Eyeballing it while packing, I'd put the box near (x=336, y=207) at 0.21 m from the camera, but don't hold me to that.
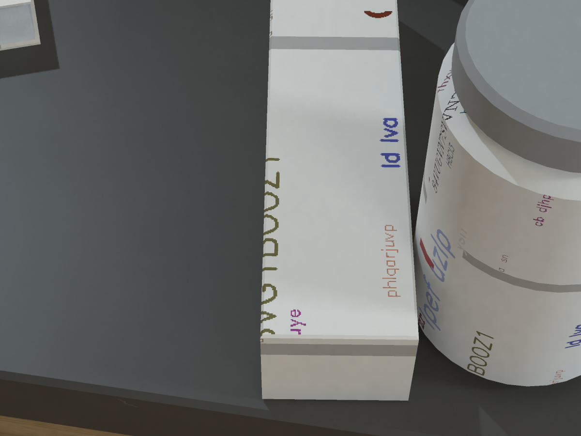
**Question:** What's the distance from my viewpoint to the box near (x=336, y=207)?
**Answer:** 0.358 m or so.

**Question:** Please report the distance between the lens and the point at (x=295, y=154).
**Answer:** Looks like 0.371 m.

